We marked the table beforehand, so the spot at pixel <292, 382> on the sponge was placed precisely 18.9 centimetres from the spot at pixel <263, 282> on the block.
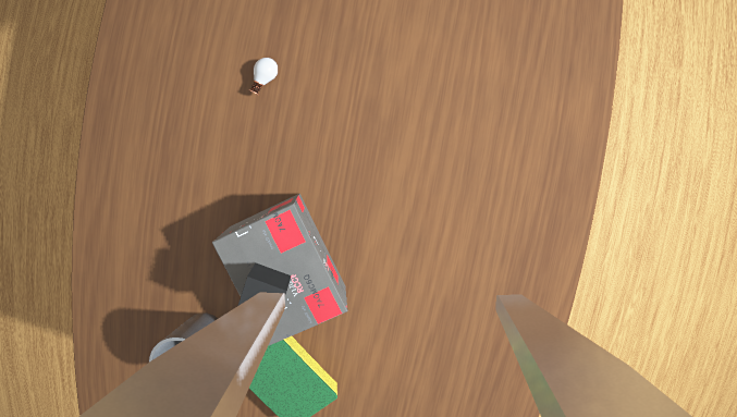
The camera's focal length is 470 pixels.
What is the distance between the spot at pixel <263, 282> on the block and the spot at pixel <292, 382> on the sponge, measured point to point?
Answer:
18.9 centimetres
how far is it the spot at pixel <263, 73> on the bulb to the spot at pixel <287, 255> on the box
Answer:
20 centimetres
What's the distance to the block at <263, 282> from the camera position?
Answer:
41.5 centimetres
